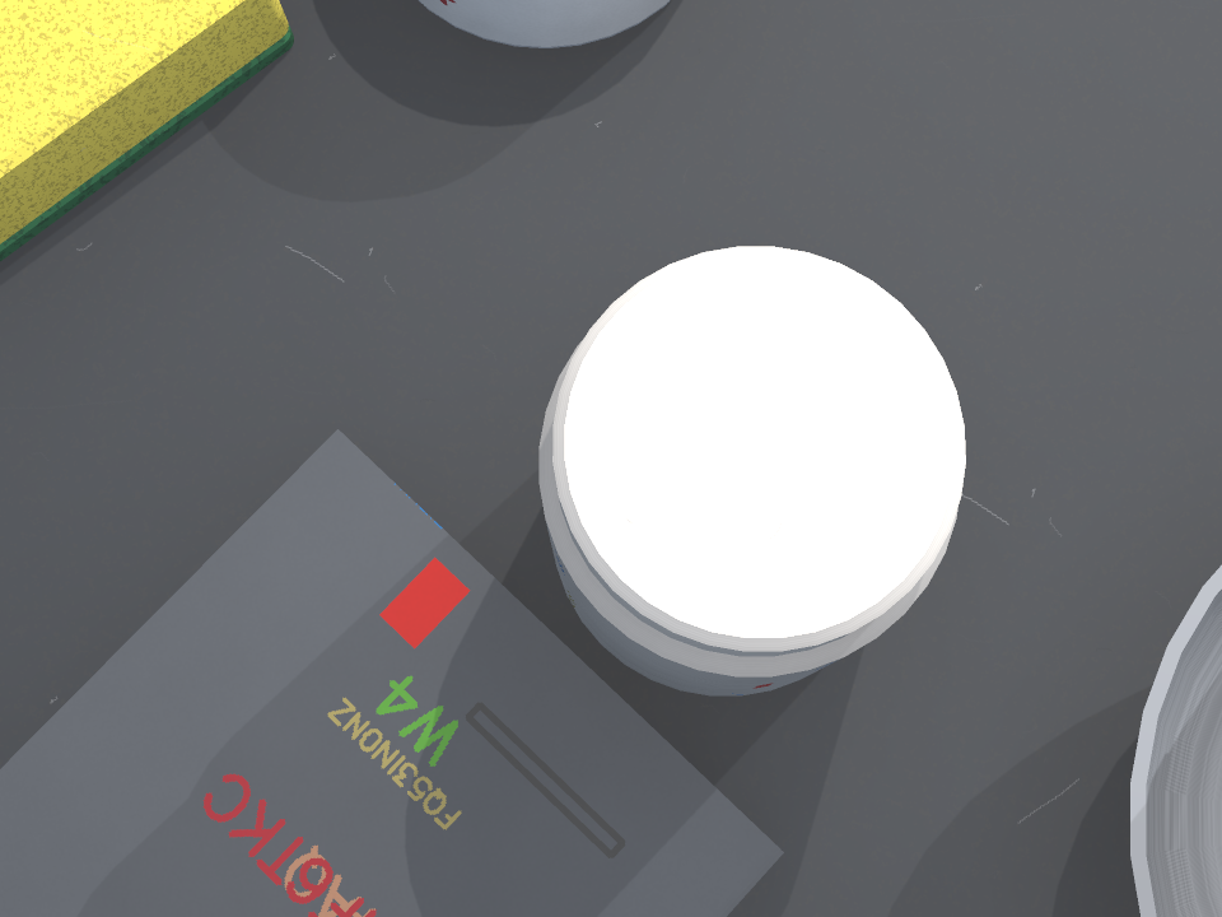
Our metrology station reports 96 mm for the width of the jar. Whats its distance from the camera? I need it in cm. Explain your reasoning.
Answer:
Real size = 9.6 cm (your figure)
Edge pixels: (550, 539), (956, 391)
Size in the image = √((956 - 550)² + (539 - 391)²) = 432 px
Focal length ≈ 1680 px
Distance from the camera = focal length × real size / size in the image = 1680 × 9.6 / 432 = 37.3 cm
